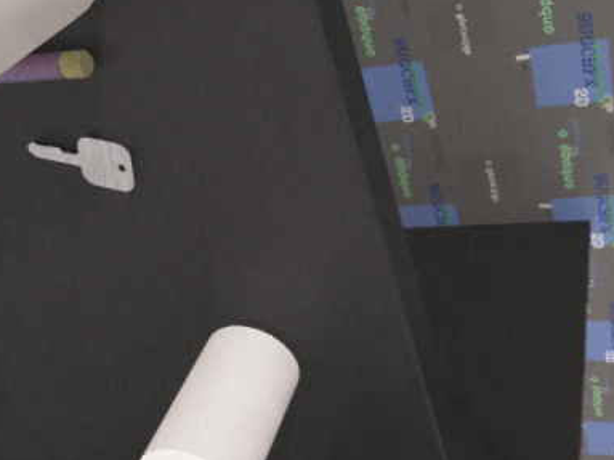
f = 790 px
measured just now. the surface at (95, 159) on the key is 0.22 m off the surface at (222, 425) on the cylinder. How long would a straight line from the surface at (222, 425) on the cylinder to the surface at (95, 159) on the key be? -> That's given as 0.22 m.
